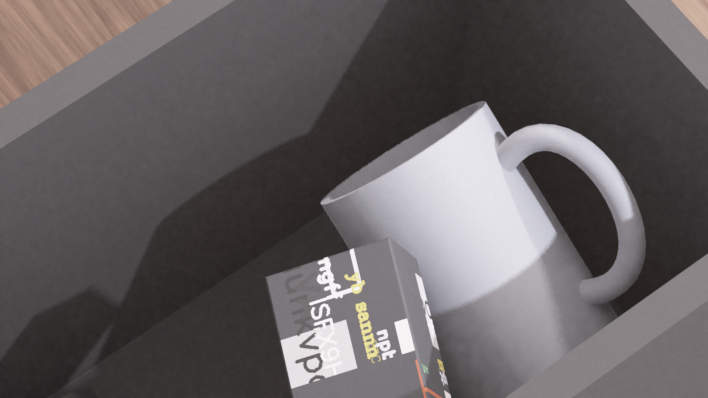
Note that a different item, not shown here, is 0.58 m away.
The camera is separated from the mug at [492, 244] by 0.87 m.
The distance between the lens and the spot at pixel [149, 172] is 0.91 m.
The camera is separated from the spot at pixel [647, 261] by 0.97 m.
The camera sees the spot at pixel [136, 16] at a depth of 1.1 m.
